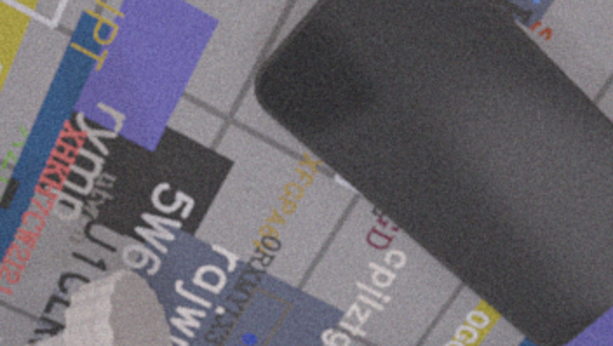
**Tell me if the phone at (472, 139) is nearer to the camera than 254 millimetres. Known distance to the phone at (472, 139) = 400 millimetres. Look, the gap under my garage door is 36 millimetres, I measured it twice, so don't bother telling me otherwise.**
Nope.

